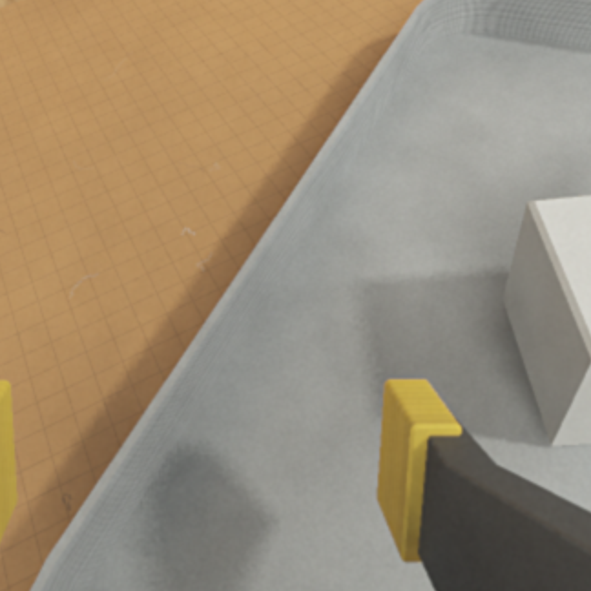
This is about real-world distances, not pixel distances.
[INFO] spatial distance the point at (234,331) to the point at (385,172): 7.7 cm.
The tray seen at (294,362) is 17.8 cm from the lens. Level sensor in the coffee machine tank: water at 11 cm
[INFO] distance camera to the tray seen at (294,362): 17.8 cm.
